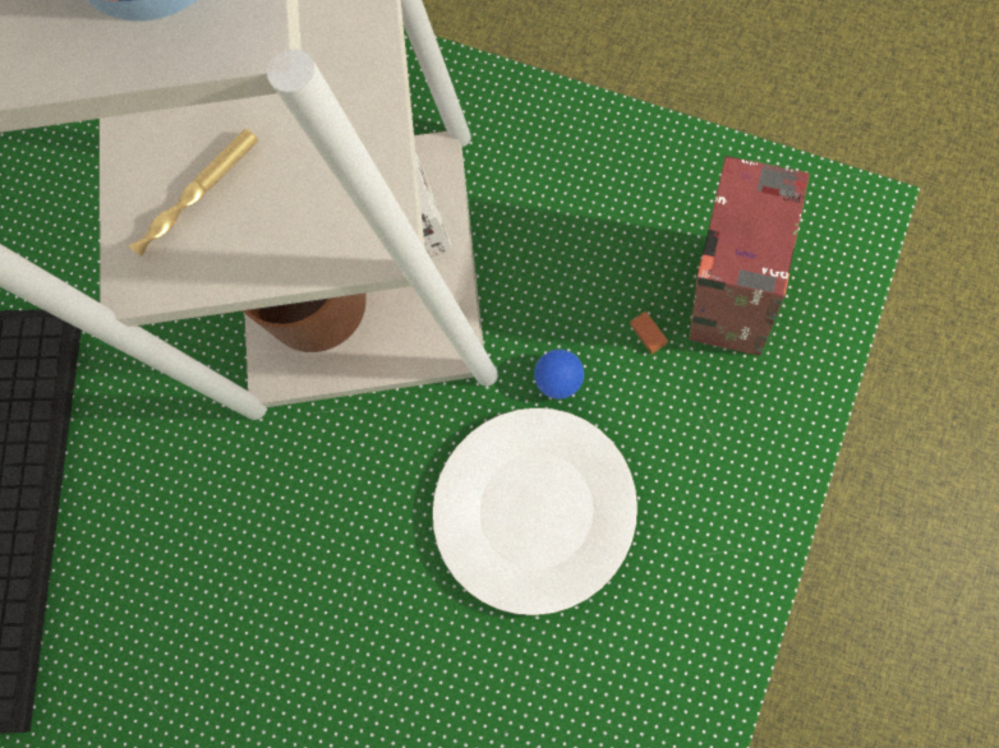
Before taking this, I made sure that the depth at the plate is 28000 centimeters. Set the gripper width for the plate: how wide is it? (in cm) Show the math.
28000 centimeters can't be right, so I'll go by the picture.
Distance from the camera ≈ 91.1 cm
Edge pixels: (462, 584), (607, 438)
Apparent size = √((607 − 462)² + (584 − 438)²) = 206 px
Focal length ≈ 1080 px
Real size = distance from the camera × apparent size ÷ focal length = 91.1 × 206 ÷ 1080 = 17.4 cm
